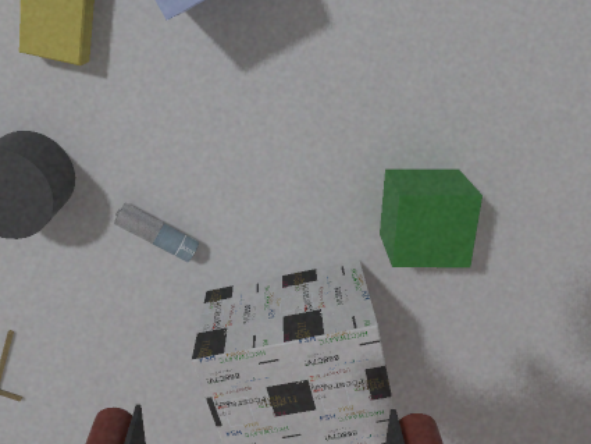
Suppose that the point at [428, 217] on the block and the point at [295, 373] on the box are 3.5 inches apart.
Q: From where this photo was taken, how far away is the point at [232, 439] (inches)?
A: The camera sees the point at [232, 439] at a depth of 10.1 inches.
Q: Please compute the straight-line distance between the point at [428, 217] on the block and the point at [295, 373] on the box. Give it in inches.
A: A straight line from the point at [428, 217] on the block to the point at [295, 373] on the box would be 3.5 inches long.
